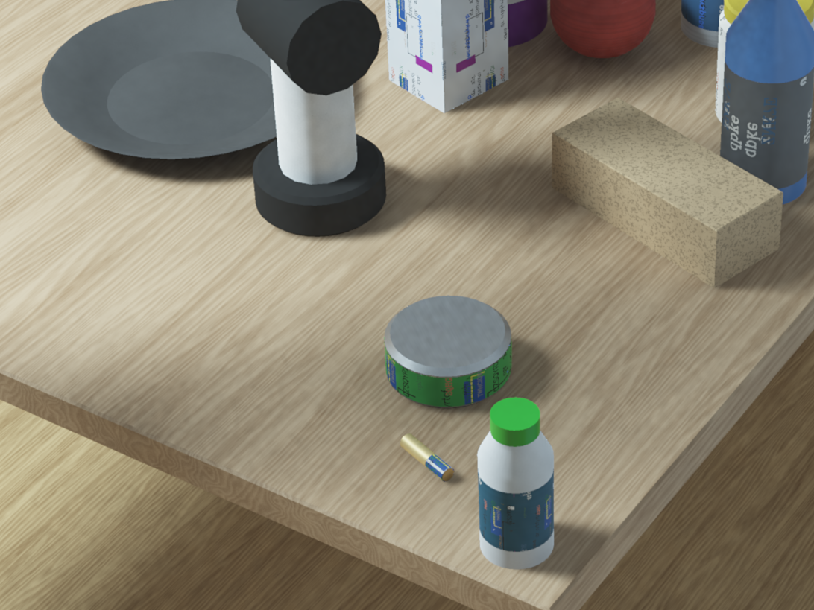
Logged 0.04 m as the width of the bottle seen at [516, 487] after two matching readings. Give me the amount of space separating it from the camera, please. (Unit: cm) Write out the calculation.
True span ≈ 4.0 cm (from the question)
Endpoints: (478, 483), (553, 483)
Span in pixels = 553 - 478 = 75 px
Focal length ≈ 2540 px
Depth = focal length × true span / span in pixels = 2540 × 4.0 / 75 = 135.5 cm
